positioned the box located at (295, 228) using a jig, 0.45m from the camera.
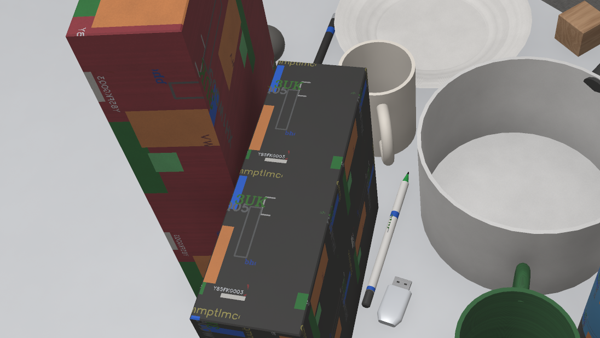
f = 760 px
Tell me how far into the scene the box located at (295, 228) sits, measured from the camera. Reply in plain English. It's 0.45m away.
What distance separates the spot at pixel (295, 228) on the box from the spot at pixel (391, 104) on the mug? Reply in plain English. 0.222m
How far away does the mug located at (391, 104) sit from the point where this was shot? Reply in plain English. 0.637m from the camera.
